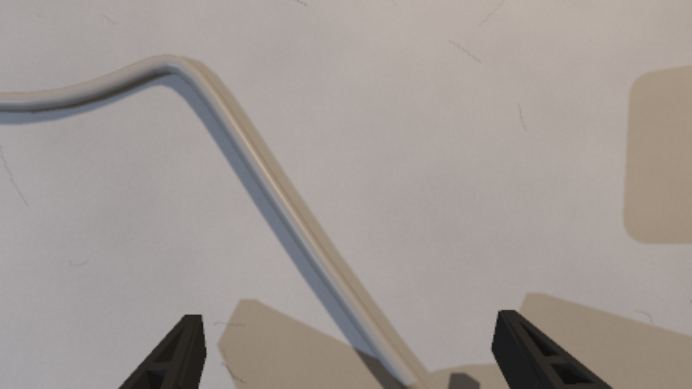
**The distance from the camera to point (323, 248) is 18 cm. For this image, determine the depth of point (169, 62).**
about 19.1 cm

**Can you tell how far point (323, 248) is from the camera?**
18 cm

